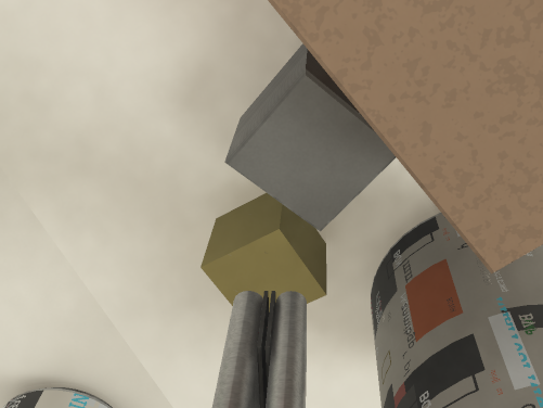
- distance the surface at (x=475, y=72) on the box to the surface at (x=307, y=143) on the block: 2.3 in
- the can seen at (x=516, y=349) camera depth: 4.8 in
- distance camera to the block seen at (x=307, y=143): 5.4 in
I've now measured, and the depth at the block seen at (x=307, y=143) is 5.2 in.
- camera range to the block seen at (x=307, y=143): 5.2 in
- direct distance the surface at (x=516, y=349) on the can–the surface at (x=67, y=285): 5.7 in
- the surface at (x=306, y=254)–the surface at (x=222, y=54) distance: 2.3 in
